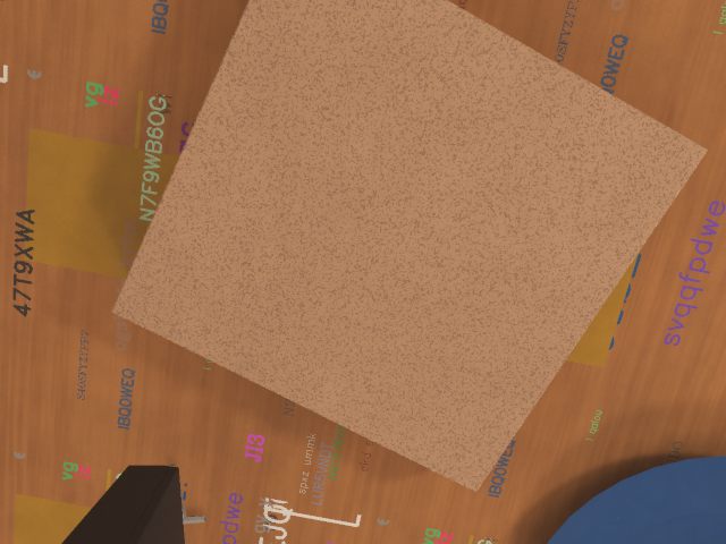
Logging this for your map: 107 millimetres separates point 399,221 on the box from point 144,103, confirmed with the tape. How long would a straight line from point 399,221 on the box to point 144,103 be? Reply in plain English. 107 millimetres, as you mentioned.
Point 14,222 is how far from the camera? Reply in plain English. The depth is 249 millimetres.
